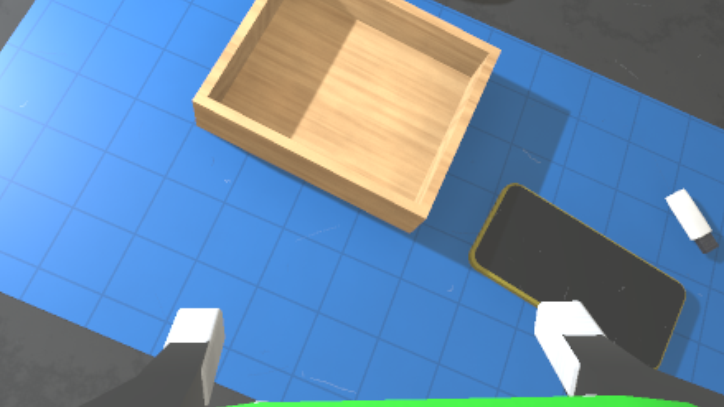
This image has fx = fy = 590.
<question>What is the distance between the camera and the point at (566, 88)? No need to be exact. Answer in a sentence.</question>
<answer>Seen from the camera, the point at (566, 88) lies at a depth of 46 cm.</answer>
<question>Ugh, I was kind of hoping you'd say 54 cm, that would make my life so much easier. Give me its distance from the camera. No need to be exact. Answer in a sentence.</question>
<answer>The z-distance from the camera to the point at (566, 88) is 46 cm.</answer>
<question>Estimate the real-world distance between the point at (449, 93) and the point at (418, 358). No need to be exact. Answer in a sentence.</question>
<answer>The distance from the point at (449, 93) to the point at (418, 358) is 19 cm.</answer>
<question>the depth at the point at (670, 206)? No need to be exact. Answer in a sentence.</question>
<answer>The distance between the lens and the point at (670, 206) is 45 cm.</answer>
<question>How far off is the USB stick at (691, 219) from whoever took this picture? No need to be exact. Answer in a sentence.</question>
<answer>The distance from the camera to the USB stick at (691, 219) is 44 cm.</answer>
